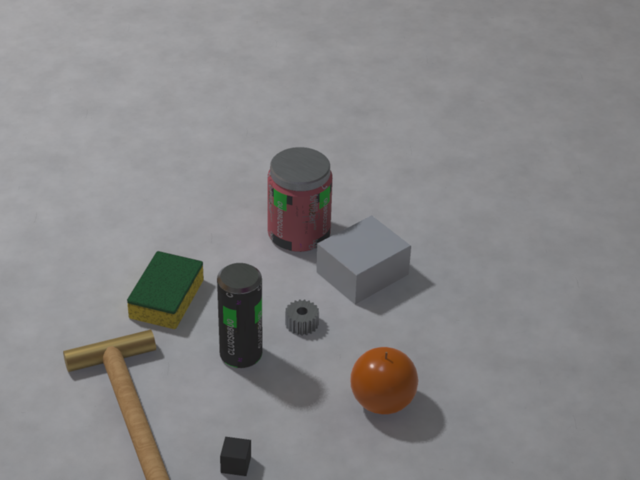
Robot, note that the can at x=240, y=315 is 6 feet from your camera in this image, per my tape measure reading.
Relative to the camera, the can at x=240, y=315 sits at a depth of 6 feet.
